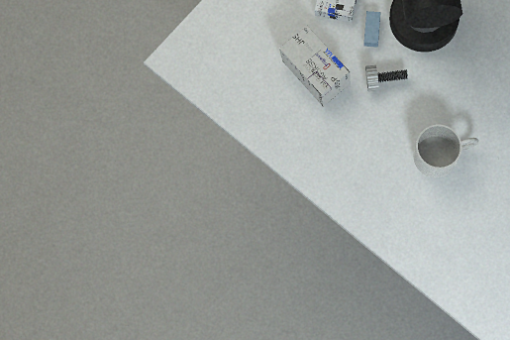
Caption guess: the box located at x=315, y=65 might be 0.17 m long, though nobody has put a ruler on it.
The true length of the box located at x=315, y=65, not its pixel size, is 0.13 m.
